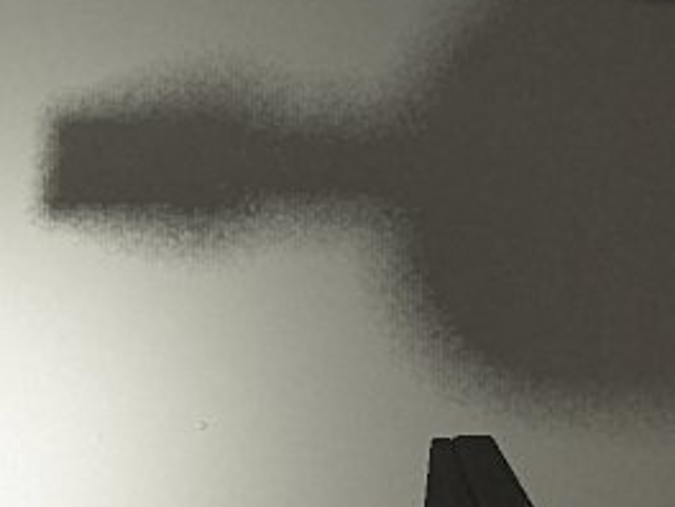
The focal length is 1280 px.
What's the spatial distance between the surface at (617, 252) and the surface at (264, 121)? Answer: 2.7 inches
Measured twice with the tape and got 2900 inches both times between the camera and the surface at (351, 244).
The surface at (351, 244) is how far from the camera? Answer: It looks closer to 9.4 inches, so I'd double-check that 2900 inches.
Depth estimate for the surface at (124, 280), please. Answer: 9.3 inches
